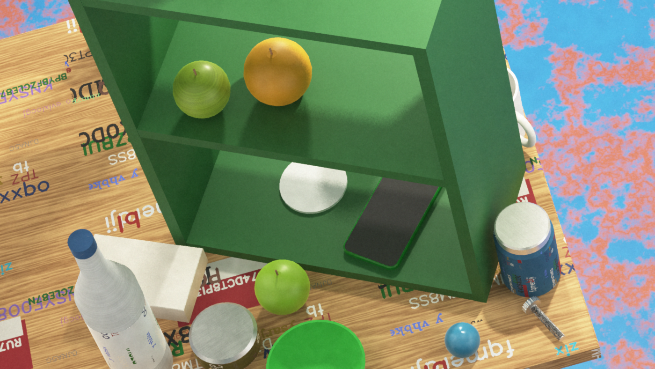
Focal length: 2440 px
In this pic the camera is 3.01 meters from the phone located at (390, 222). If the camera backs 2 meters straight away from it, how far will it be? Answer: 5.01 meters
